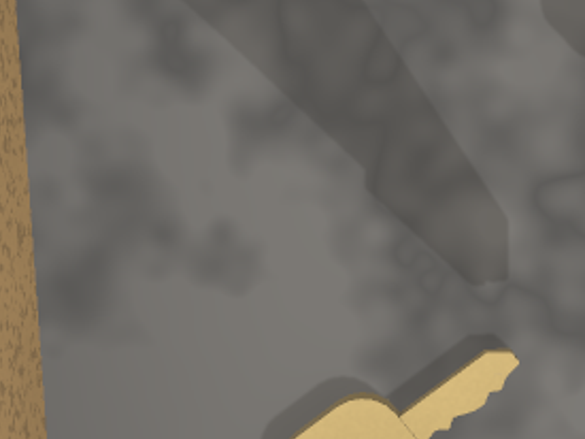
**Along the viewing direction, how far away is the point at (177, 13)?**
~19 centimetres.

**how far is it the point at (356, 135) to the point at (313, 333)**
~3 centimetres.

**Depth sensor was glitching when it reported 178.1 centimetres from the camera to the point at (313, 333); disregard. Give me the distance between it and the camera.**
~19.8 centimetres.

